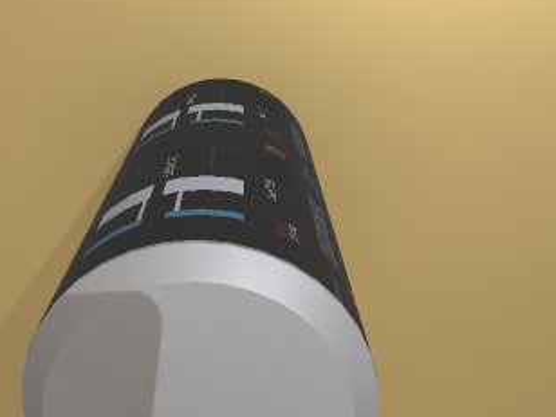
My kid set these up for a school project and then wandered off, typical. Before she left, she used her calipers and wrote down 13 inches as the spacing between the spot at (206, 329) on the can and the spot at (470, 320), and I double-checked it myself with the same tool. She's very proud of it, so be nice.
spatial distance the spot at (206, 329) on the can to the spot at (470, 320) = 13 inches
